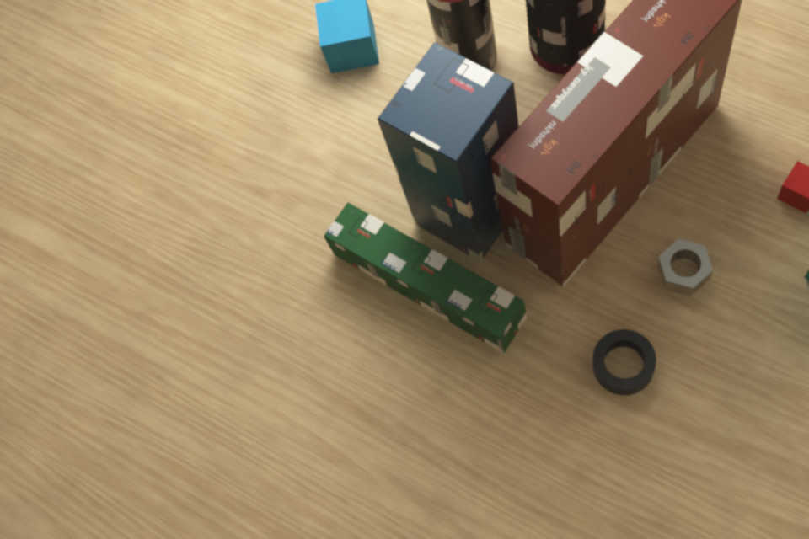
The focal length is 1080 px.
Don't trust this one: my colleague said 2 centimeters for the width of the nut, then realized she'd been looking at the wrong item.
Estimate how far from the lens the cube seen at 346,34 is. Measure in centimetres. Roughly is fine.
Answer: The cube seen at 346,34 sits about 98 centimeters away.
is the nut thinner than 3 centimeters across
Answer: nope
